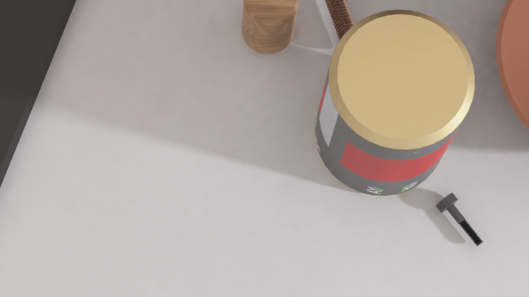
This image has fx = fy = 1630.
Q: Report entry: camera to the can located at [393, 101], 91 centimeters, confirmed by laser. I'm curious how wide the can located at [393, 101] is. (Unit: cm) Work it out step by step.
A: Distance from the camera = 91.0 cm (as stated)
Opposite edges: (324, 86), (462, 120)
Span in pixels = √((462 - 324)² + (120 - 86)²) = 142 px
Physical span = distance from the camera × span in pixels / focal length = 91.0 × 142 / 1630 = 7.9 cm
